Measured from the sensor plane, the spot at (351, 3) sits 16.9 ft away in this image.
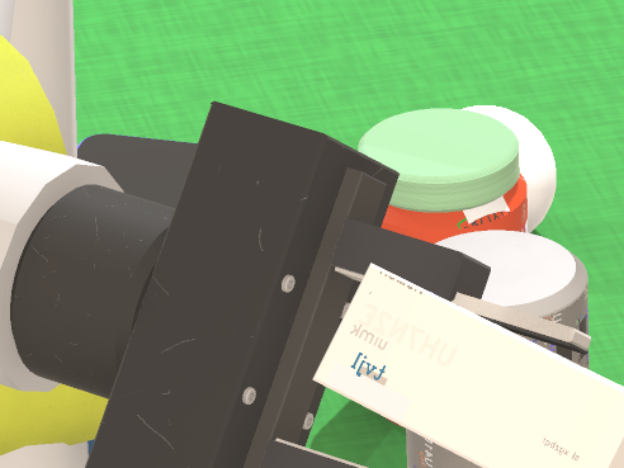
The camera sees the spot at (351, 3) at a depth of 16.9 ft.
